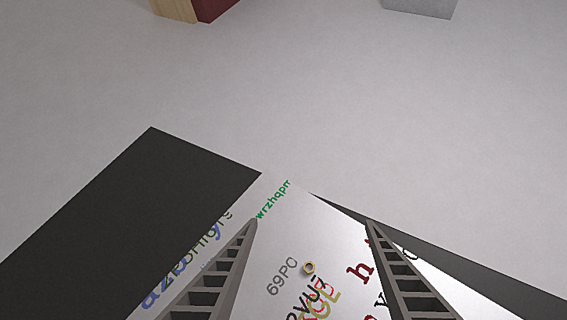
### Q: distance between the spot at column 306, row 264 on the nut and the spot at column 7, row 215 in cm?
around 142.8cm

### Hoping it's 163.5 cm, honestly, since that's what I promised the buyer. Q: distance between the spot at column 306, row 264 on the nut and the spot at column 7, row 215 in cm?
around 142.8cm

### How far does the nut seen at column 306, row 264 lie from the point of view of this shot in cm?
around 24.6cm

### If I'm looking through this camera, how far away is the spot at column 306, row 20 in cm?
around 182.3cm

